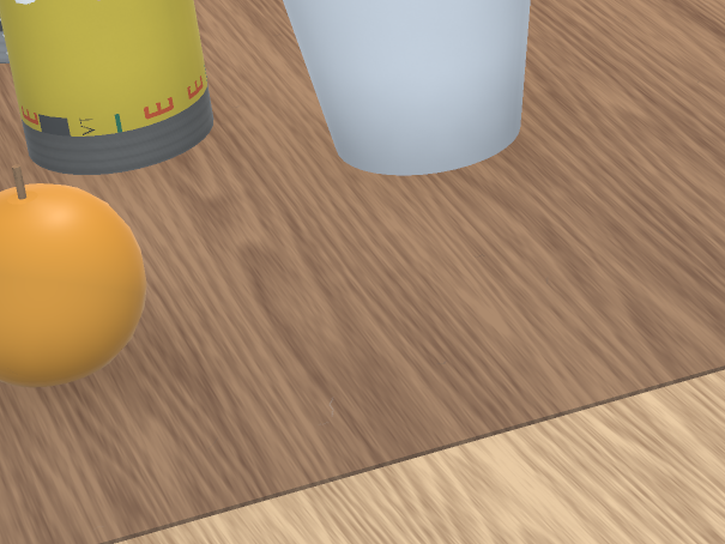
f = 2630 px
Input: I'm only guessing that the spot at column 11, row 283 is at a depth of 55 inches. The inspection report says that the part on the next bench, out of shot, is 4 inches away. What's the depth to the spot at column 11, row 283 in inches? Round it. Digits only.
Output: 29
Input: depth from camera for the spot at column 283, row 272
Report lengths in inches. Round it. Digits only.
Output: 33
